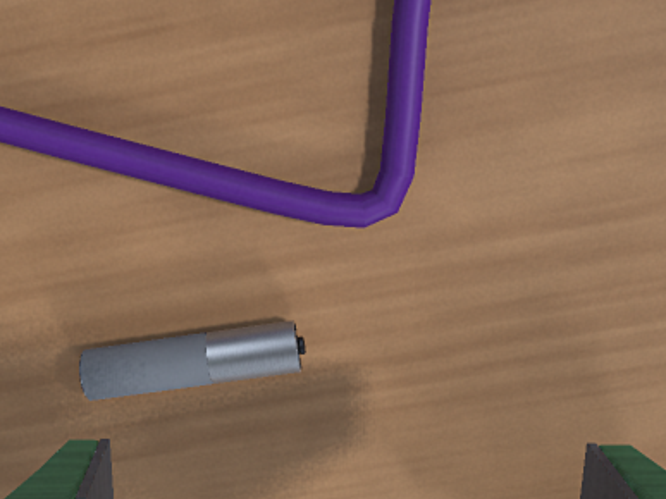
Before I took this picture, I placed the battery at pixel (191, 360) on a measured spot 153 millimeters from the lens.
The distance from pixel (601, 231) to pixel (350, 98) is 57 millimeters.
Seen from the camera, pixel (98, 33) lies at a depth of 147 millimeters.
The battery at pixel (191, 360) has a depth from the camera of 153 millimeters.
